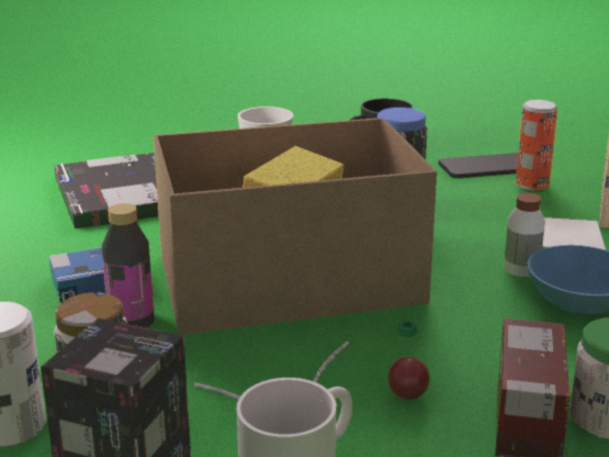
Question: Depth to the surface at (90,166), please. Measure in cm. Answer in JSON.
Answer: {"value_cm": 148.6}

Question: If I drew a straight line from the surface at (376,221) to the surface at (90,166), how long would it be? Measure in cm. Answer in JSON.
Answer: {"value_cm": 59.3}

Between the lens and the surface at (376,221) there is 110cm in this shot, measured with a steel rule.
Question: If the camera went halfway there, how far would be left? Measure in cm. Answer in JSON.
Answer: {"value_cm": 55}

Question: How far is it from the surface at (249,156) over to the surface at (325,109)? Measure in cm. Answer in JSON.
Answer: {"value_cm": 65.4}

